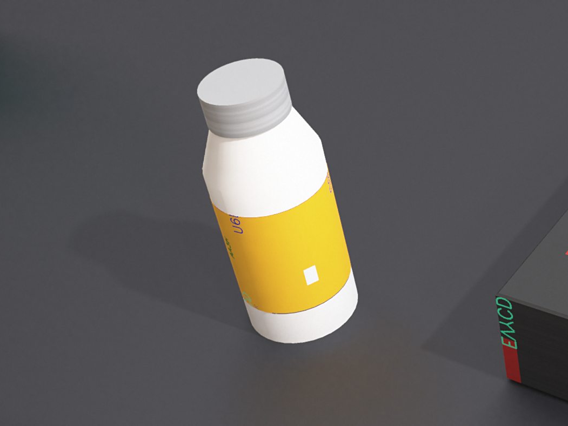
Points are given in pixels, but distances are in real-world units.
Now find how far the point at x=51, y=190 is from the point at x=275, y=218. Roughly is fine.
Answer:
Around 0.2 m
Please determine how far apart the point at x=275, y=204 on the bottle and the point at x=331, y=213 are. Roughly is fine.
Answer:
Around 0.03 m
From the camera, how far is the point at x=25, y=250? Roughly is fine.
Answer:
Around 0.49 m
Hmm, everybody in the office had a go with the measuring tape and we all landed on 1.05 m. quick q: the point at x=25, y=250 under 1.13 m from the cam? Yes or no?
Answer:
Yes
